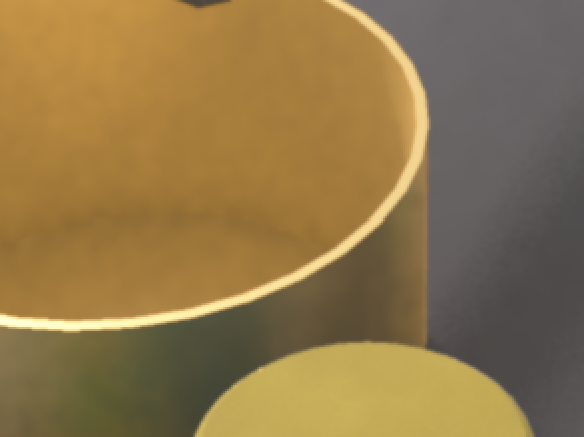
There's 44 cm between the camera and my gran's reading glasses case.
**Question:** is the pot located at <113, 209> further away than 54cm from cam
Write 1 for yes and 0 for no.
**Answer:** 1

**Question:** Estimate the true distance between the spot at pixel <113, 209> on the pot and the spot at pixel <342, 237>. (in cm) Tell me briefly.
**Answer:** Looks like 7.7cm.

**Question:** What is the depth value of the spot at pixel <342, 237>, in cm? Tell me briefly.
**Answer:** Close to 79cm.

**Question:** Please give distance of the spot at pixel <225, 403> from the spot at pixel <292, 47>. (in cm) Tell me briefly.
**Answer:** ~18.9cm

